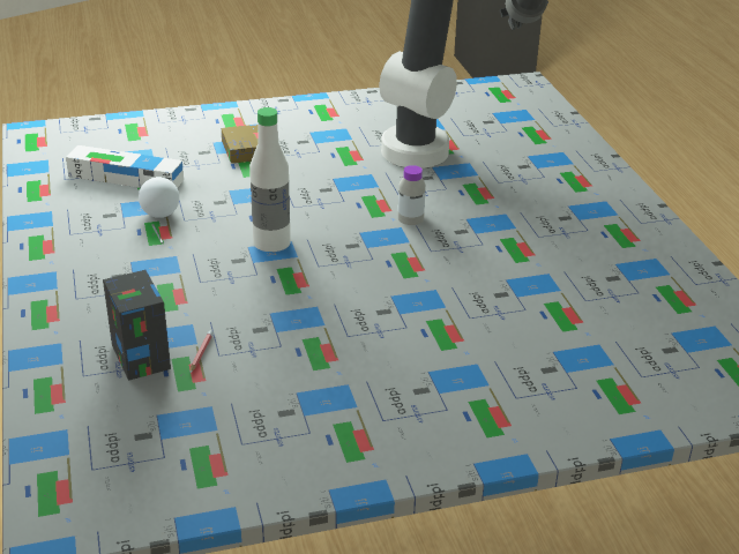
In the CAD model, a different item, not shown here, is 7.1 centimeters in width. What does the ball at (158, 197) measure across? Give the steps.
Distance ≈ 181.0 cm
Edges: (139, 197), (179, 197)
Apparent span = 179 - 139 = 40 px
Focal length ≈ 1110 px
True span = distance * apparent span / focal length = 181.0 * 40 / 1110 = 6.5 cm
